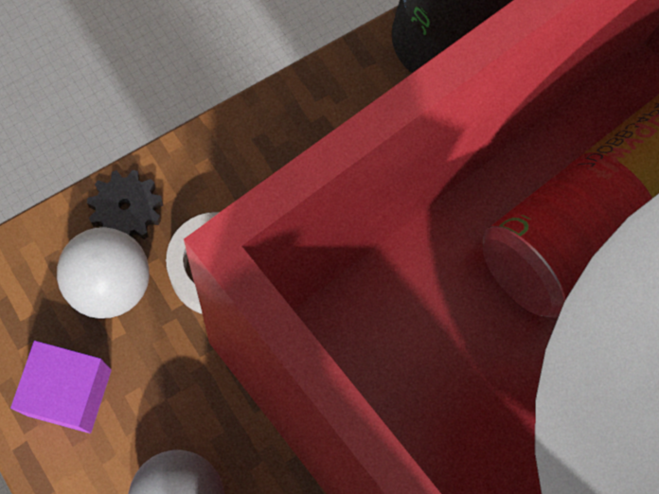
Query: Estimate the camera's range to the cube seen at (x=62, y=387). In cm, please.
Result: 39.5 centimetres.
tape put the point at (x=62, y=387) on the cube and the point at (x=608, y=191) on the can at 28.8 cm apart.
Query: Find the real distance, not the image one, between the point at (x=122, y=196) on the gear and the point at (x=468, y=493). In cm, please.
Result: 24.3 centimetres.
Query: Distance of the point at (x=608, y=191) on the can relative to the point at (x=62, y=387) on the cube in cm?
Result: 28.8 centimetres.
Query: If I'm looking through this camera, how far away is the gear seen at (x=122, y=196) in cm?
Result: 49.2 centimetres.
